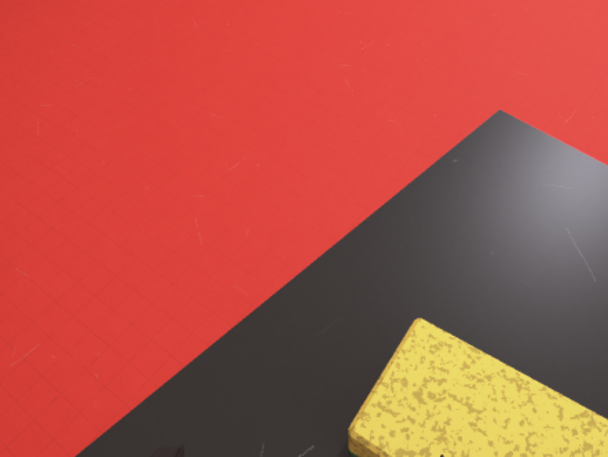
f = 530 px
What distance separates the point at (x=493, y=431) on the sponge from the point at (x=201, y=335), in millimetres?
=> roughly 143 mm
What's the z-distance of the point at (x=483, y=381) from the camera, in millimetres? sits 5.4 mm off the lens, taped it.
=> Roughly 217 mm. The 5.4 mm figure must have the wrong number or unit.
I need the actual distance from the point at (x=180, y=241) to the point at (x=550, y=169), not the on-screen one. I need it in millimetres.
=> roughly 229 mm
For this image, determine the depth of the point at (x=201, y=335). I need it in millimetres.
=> roughly 272 mm
